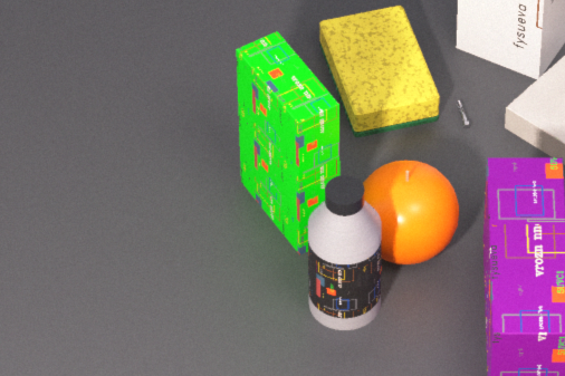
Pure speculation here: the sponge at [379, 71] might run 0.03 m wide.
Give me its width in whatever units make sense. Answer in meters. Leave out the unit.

0.08

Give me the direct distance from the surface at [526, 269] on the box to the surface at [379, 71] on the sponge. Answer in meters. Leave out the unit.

0.3

